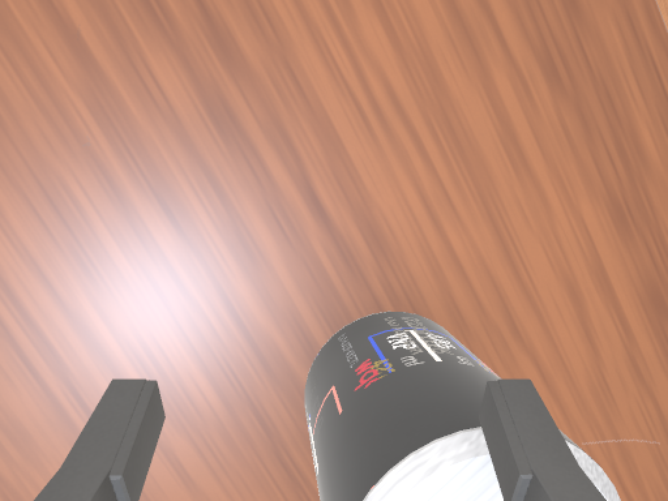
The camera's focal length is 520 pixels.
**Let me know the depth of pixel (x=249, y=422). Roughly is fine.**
~0.22 m

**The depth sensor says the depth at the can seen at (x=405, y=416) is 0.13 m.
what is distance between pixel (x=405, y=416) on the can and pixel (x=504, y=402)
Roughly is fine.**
~0.03 m

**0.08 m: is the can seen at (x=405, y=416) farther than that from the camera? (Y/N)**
Y

